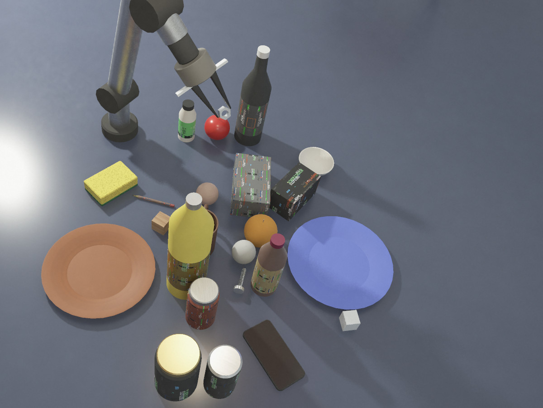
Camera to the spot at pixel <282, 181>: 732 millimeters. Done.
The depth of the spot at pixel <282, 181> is 732 millimeters.
